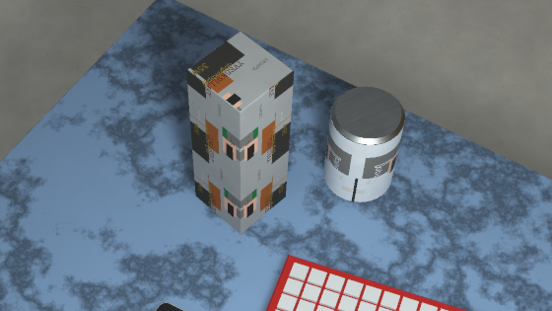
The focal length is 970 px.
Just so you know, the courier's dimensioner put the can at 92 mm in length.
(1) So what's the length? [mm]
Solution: 92 mm.
